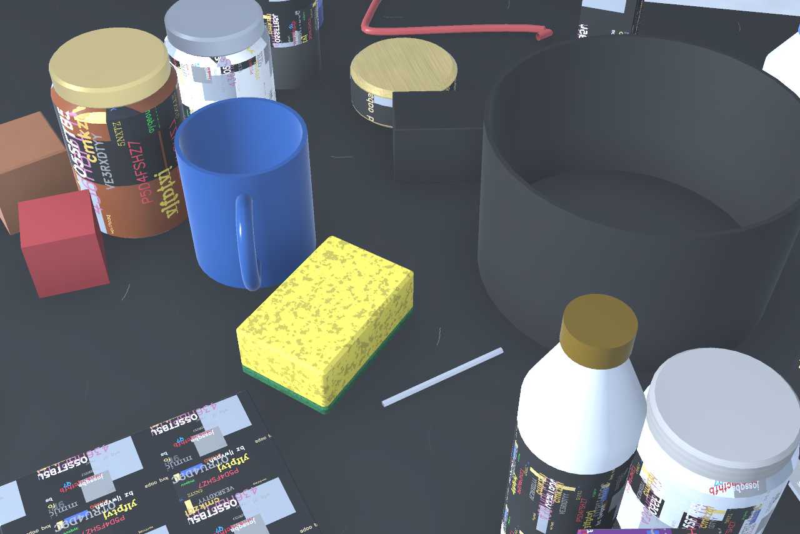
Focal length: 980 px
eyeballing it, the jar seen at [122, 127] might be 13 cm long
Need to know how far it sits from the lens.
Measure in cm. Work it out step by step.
Real size ≈ 13.9 cm
Edge pixels: (97, 29), (157, 234)
Size in pixels = sqrt((157 - 97)^2 + (234 - 29)^2) = 214 px
Depth = focal length * real size / size in pixels = 980 * 13.9 / 214 = 63.7 cm
